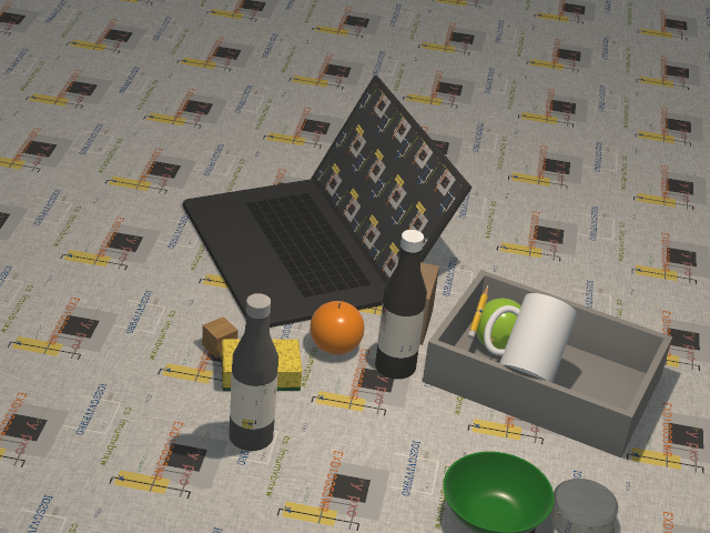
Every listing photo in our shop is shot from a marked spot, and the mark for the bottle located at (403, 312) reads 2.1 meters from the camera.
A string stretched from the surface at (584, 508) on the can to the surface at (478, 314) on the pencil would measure 0.39 meters.
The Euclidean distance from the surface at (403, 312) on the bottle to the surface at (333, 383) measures 0.16 meters.
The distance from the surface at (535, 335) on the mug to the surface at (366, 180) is 0.51 meters.
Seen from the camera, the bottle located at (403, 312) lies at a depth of 2.1 meters.
